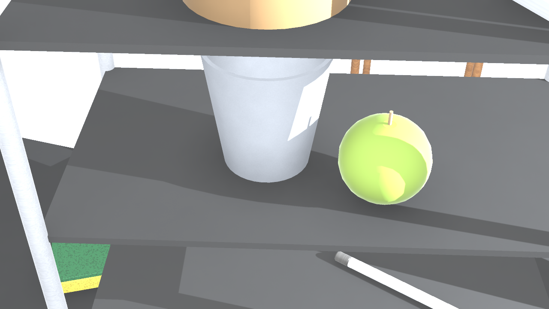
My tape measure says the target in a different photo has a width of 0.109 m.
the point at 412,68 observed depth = 2.81 m
